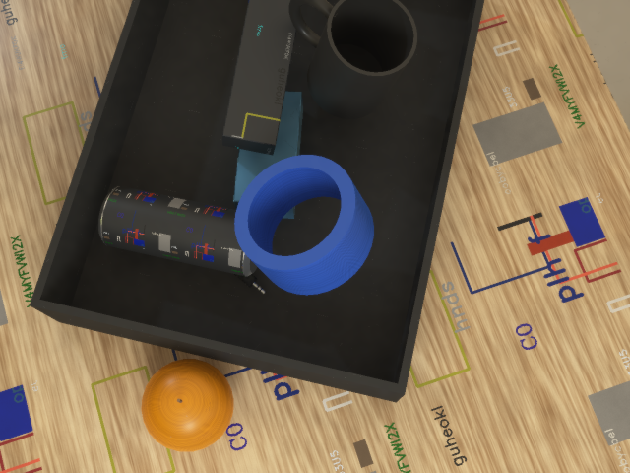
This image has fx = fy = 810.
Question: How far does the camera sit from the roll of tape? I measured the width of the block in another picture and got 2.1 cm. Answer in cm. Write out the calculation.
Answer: Actual span ~ 10.9 cm
Endpoints: (257, 175), (355, 272)
Span in the image = sqrt((355 - 257)**2 + (272 - 175)**2) = 138 px
Depth = focal length * actual span / span in the image = 810 * 10.9 / 138 = 64.0 cm
